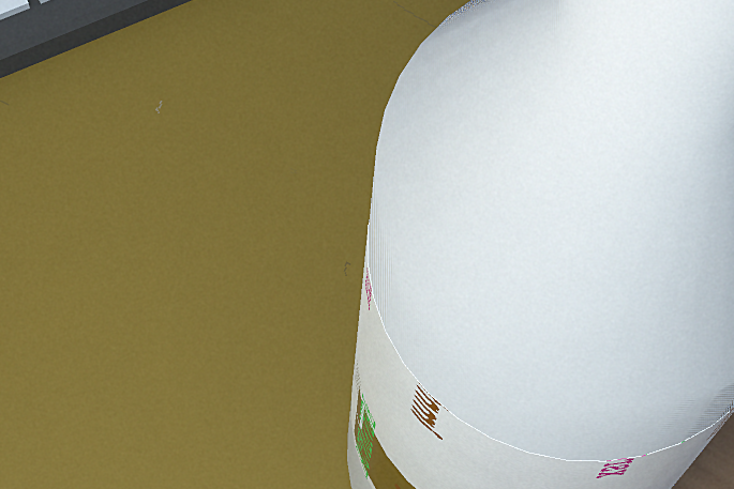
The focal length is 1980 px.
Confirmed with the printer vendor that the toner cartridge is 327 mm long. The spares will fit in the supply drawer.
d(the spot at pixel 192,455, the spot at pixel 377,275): 169 mm
